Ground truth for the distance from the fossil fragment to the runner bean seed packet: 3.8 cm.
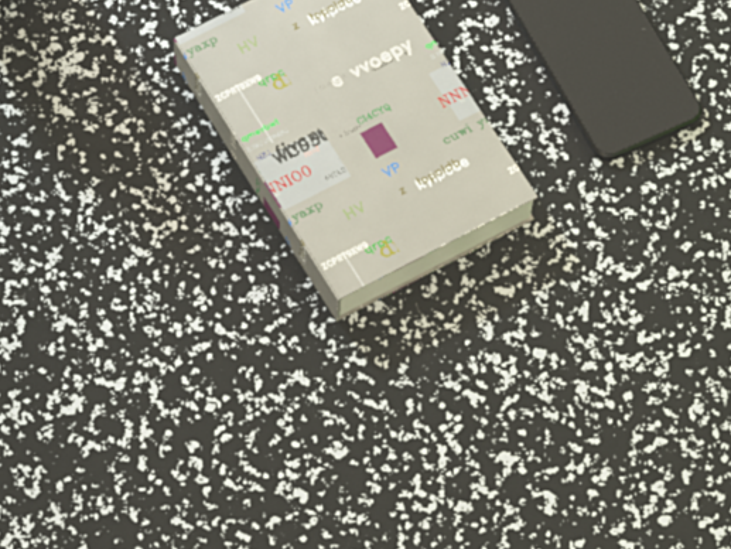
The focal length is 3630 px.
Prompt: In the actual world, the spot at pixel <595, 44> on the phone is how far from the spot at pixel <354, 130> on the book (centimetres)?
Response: ~16 cm

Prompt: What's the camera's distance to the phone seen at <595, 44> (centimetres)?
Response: ~217 cm

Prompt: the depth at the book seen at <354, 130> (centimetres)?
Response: ~211 cm

